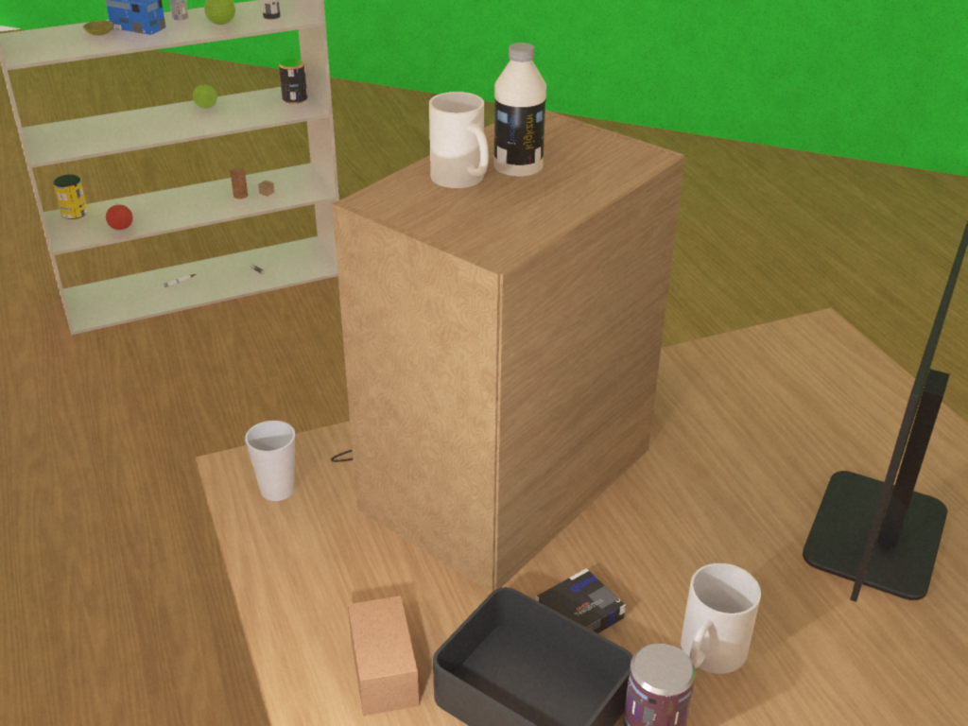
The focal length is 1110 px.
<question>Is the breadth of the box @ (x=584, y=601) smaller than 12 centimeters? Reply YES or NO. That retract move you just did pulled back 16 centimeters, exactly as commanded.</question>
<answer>YES.</answer>
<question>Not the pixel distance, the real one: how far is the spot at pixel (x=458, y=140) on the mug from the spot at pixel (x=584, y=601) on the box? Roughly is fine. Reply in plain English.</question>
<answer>Measured point to point, the spot at pixel (x=458, y=140) on the mug and the spot at pixel (x=584, y=601) on the box are 62 centimeters apart.</answer>
